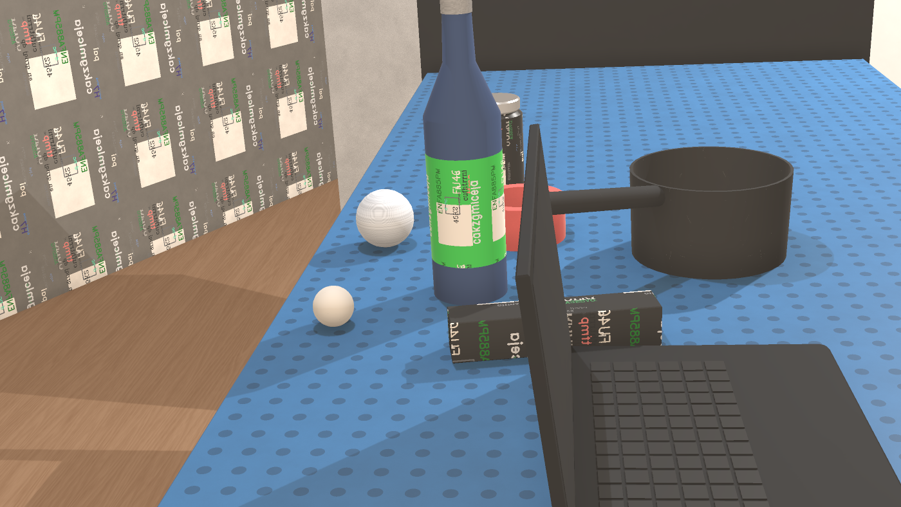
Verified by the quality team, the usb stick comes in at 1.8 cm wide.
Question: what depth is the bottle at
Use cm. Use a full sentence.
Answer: Relative to the camera, the bottle sits at a depth of 104.7 cm.

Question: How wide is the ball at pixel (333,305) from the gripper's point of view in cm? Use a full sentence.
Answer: The ball at pixel (333,305) has a width of 3.9 cm.

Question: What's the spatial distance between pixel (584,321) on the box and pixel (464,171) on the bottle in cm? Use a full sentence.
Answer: Taking depth into account, pixel (584,321) on the box and pixel (464,171) on the bottle are 19 cm apart.

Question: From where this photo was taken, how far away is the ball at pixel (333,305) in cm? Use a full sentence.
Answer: In camera coordinates, the ball at pixel (333,305) has a depth of 104.2 cm.

